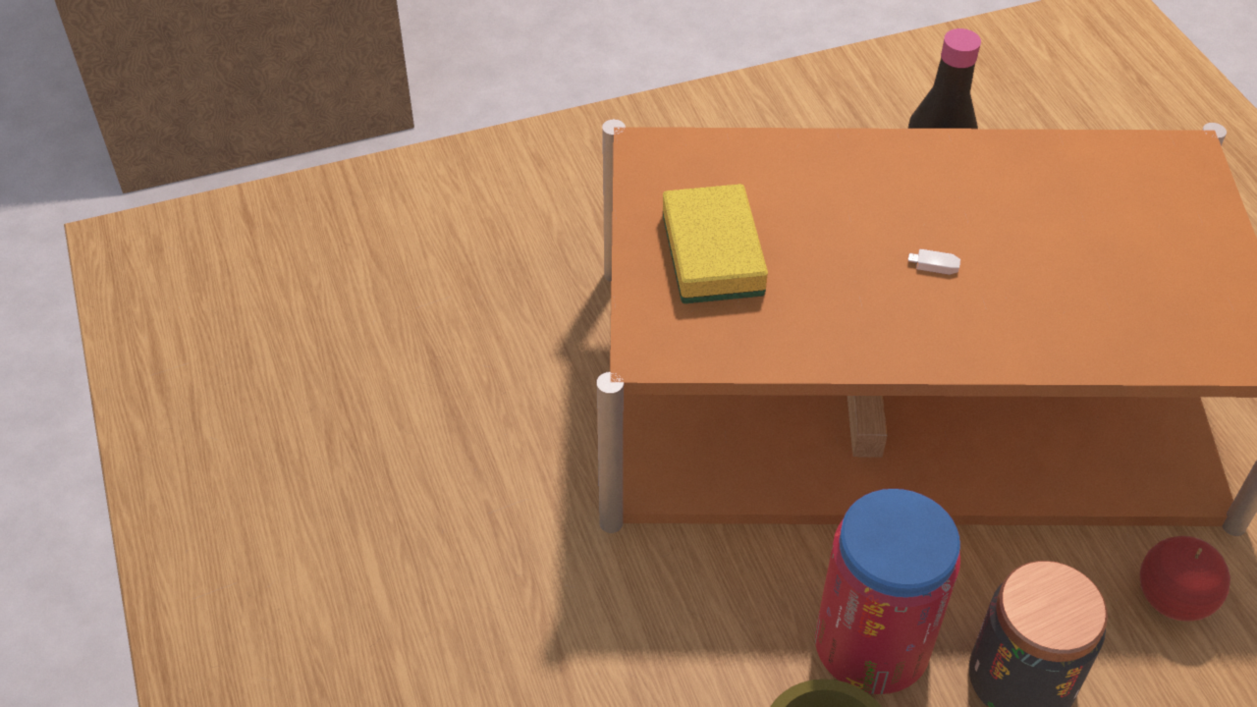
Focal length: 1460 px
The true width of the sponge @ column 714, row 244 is 2.6 inches.
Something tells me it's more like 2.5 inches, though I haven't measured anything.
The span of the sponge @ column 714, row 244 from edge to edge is 2.6 inches.
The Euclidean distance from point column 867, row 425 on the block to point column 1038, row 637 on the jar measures 9.9 inches.
